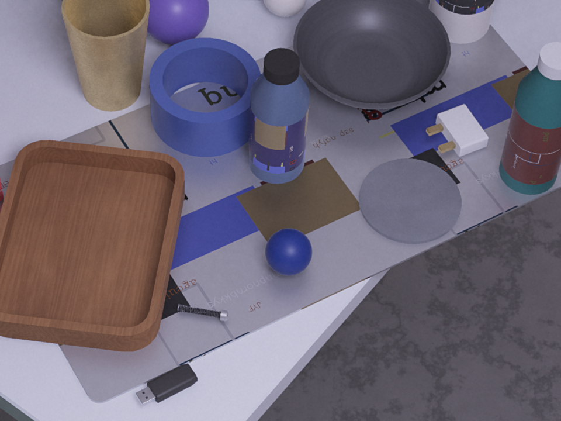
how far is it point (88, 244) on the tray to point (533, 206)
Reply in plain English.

About 1.29 meters apart.

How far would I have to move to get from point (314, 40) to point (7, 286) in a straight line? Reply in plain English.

I'd say 0.38 meters.

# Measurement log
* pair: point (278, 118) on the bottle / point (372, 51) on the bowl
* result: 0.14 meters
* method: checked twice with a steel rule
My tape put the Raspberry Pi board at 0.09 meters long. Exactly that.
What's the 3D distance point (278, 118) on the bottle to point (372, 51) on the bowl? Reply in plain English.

Straight line: 0.14 meters.

